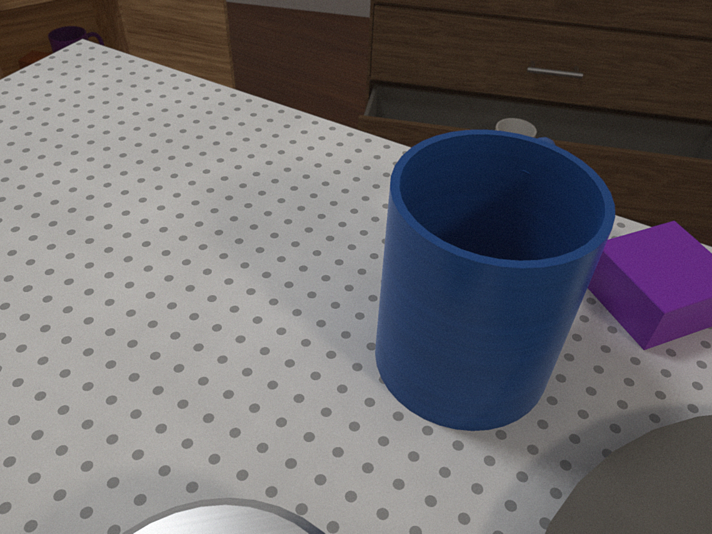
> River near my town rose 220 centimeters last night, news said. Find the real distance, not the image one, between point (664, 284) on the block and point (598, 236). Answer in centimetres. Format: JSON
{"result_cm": 9.2}
